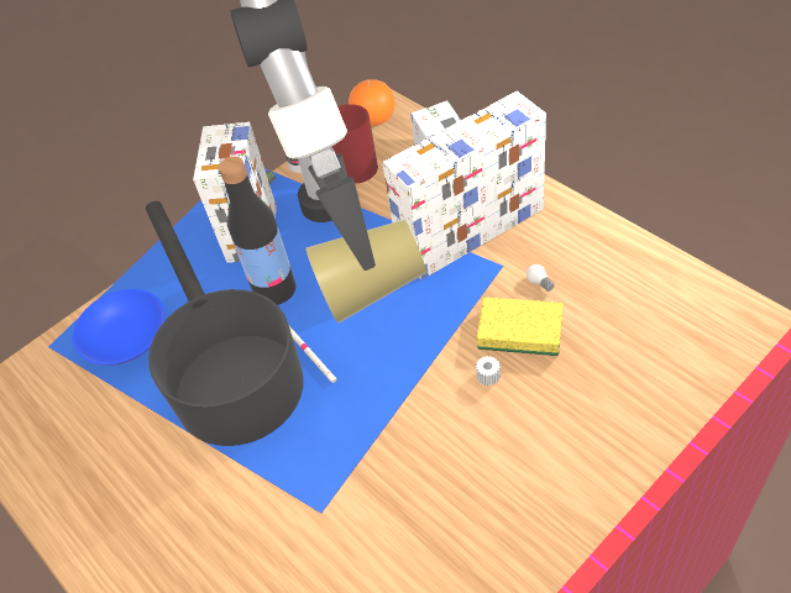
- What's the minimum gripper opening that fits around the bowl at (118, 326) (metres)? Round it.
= 0.12
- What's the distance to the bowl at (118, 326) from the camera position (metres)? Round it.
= 1.17
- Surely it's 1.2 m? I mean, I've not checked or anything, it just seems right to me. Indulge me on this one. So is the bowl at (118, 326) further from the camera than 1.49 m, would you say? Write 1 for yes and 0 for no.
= 0
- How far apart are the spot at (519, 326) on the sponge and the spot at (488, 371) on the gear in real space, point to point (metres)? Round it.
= 0.07
